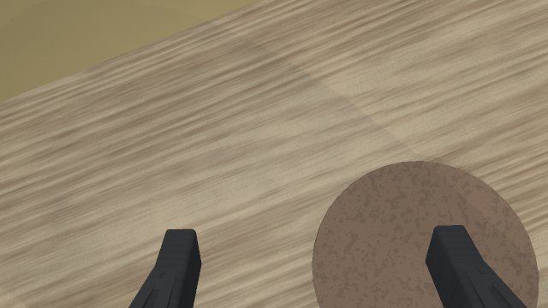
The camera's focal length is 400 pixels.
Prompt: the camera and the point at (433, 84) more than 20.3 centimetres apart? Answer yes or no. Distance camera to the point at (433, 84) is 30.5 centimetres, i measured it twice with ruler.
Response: Yes

